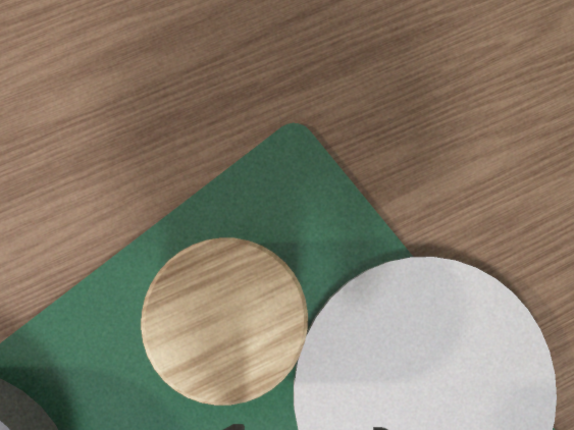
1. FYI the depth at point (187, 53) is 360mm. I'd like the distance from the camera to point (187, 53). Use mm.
360mm
